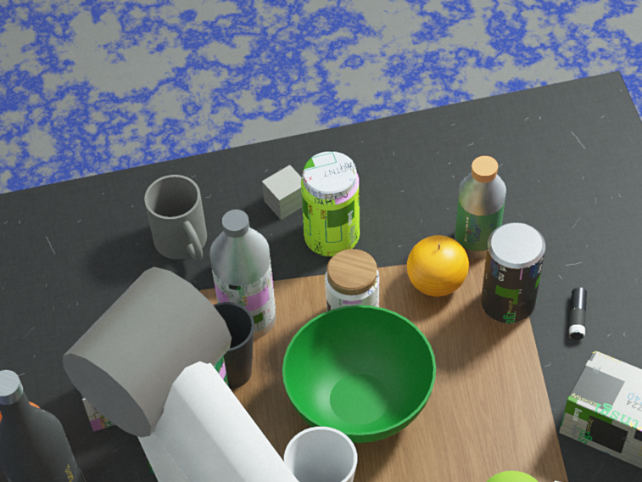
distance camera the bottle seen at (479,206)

1.7 m

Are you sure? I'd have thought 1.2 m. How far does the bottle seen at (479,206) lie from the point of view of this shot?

1.7 m

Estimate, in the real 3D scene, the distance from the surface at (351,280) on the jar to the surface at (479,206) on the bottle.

0.2 m

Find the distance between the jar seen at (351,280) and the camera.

1.7 m

